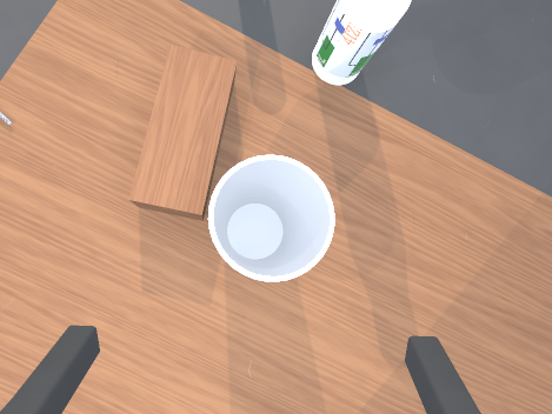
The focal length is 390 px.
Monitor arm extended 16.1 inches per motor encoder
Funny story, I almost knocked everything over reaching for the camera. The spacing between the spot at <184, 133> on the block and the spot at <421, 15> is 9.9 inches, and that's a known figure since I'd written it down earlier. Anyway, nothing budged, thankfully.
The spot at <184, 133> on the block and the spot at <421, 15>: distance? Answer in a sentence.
The Euclidean distance from the spot at <184, 133> on the block to the spot at <421, 15> measures 9.9 inches.
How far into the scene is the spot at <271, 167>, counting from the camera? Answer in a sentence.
The distance from the camera to the spot at <271, 167> is 9.1 inches.
